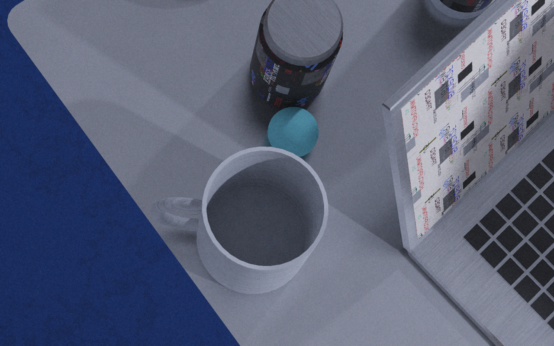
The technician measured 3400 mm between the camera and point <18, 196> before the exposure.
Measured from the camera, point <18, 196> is 3400 mm away.
